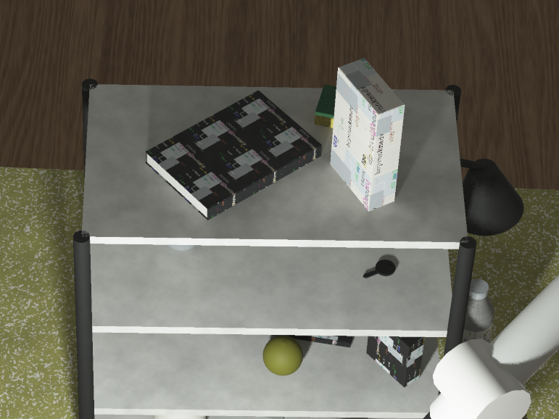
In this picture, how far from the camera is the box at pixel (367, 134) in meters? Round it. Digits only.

3

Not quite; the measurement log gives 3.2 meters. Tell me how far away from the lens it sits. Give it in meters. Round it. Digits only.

3.2

